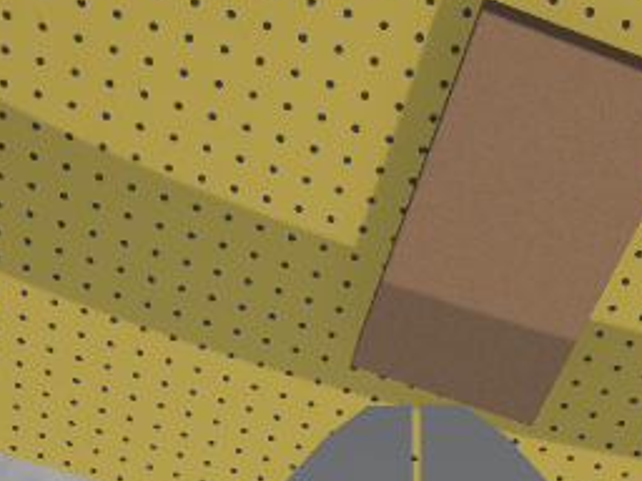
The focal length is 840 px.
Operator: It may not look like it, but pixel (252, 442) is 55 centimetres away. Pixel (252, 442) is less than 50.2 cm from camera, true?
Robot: No.
